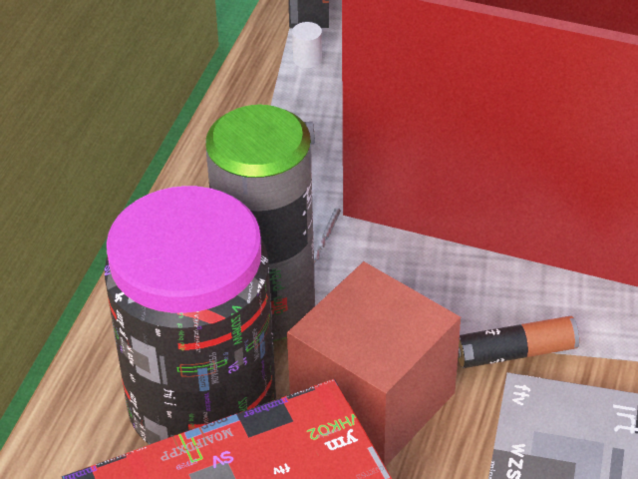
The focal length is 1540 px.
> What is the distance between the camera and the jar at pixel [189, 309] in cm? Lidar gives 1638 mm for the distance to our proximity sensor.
Approximately 71.4 cm.
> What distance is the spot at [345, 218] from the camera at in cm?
About 91.9 cm from the camera.
